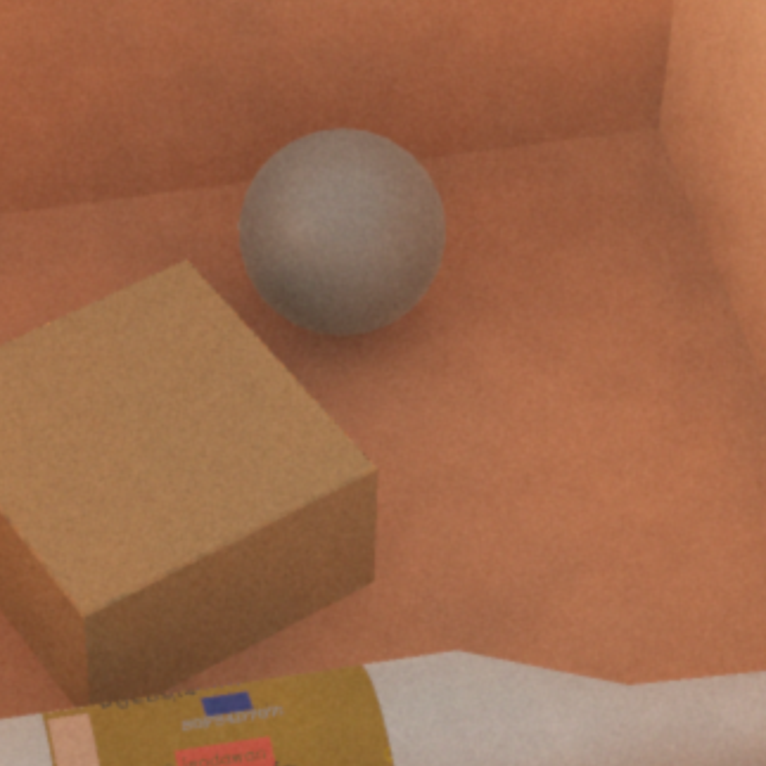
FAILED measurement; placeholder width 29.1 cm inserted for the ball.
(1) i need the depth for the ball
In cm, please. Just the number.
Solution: 81.1
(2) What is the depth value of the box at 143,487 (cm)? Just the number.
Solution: 75.3
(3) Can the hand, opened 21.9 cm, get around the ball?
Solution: yes
